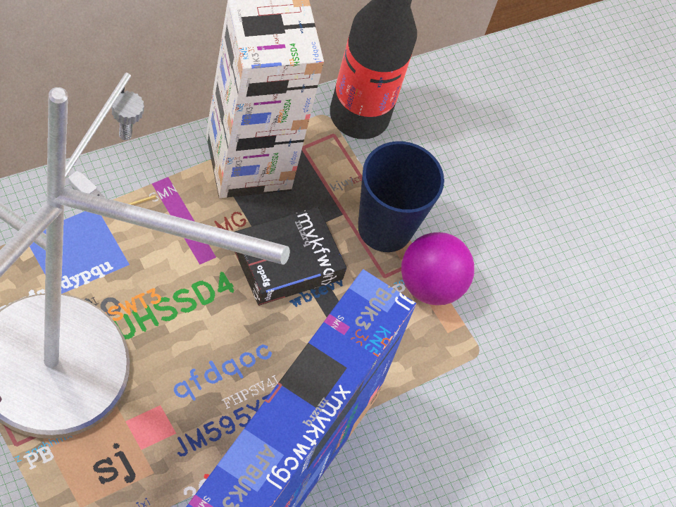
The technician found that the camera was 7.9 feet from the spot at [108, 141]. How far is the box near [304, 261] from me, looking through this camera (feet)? 5.3 feet.
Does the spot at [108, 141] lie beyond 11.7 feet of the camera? No.
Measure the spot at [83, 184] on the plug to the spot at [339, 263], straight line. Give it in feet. 0.8 feet.
